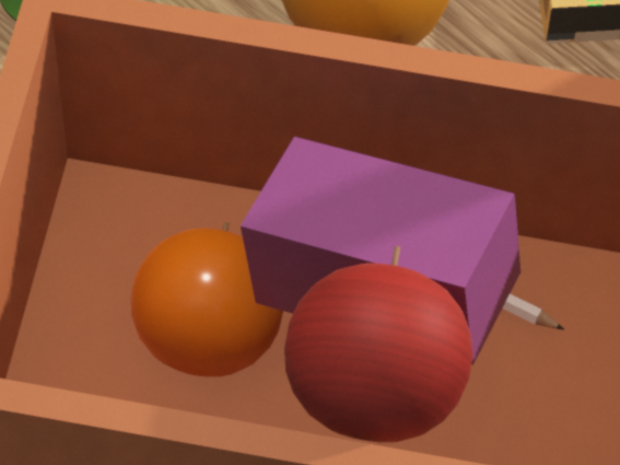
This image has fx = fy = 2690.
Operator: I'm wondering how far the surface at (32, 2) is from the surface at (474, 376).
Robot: Somewhere around 10 inches.
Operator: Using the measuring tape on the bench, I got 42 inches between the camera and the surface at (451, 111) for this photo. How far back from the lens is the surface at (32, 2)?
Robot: Depth: 41.8 inches.
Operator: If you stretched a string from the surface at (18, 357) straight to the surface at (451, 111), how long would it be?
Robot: Straight line: 8.1 inches.
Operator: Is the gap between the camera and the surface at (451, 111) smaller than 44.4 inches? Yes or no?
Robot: yes
